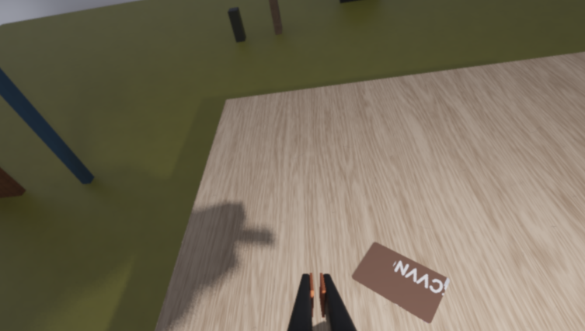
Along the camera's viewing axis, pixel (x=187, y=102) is 200.8 centimetres out.
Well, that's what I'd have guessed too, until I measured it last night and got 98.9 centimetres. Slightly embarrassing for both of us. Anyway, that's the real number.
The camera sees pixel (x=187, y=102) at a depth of 98.9 centimetres.
